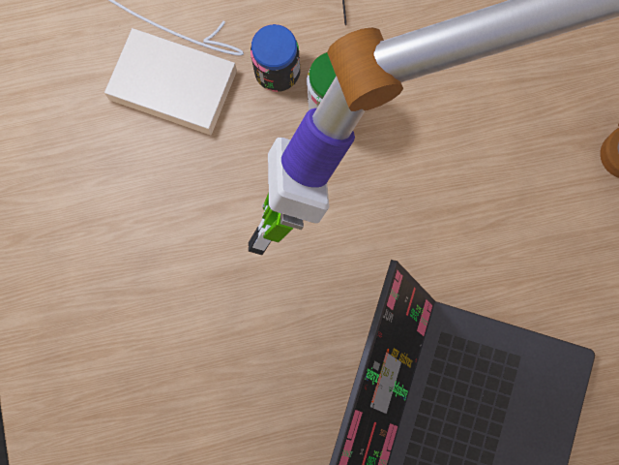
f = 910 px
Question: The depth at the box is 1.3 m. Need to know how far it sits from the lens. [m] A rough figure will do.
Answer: The box sits 1.3 m from the camera.

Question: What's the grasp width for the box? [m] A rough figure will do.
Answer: The box has a width of 0.1 m.

